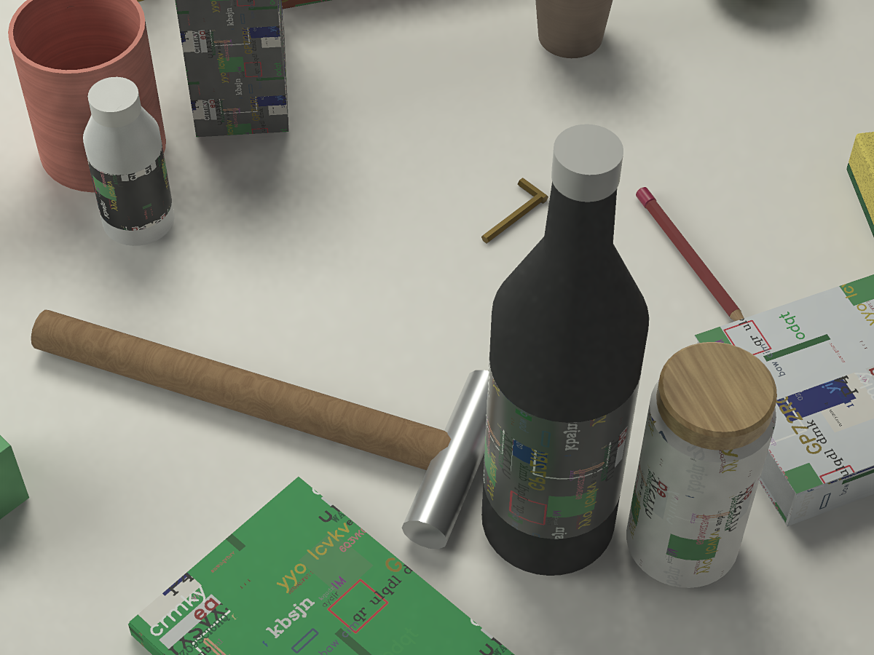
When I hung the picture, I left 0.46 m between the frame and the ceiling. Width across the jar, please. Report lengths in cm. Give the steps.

Distance ≈ 85.6 cm
Edges: (640, 454), (760, 475)
Span in pixels = √((760 − 640)² + (475 − 454)²) = 122 px
Focal length ≈ 1680 px
Actual span = distance × span in pixels ÷ focal length = 85.6 × 122 ÷ 1680 = 6.2 cm
